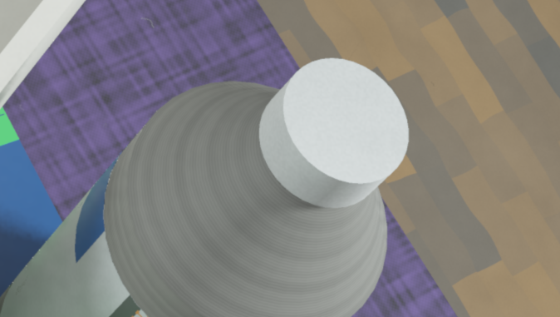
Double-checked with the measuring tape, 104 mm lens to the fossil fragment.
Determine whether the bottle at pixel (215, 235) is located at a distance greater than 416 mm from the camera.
yep
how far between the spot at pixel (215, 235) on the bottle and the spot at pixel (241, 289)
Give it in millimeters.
around 14 mm
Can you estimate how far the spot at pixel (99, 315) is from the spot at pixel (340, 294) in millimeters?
around 59 mm
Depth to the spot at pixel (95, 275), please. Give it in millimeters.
around 607 mm
